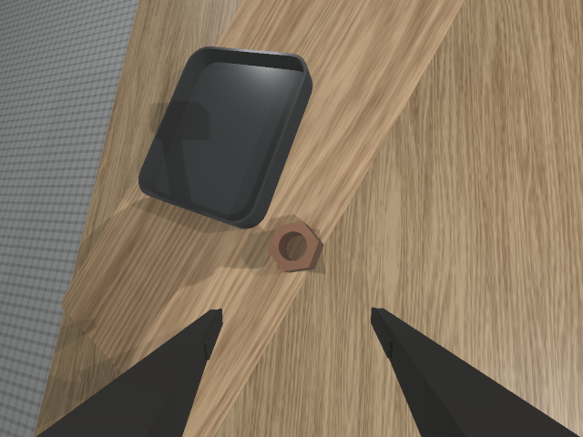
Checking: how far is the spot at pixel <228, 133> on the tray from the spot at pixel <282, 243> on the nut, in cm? about 13.7 centimetres
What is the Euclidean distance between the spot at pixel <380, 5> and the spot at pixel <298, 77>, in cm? about 10.5 centimetres
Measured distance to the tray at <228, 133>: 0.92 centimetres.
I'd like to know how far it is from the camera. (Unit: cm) 0.92 centimetres can't be right. It looks like about 30.8 centimetres.
